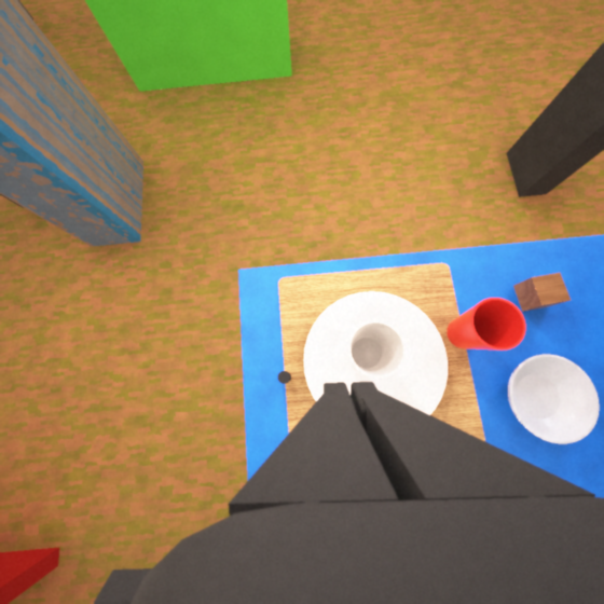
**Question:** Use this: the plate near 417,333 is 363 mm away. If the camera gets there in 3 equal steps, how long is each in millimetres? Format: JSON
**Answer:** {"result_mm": 121}

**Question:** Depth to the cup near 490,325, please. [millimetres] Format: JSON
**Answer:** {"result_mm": 343}

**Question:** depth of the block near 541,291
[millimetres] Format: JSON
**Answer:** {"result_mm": 347}

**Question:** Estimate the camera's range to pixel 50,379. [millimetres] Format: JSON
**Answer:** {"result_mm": 976}

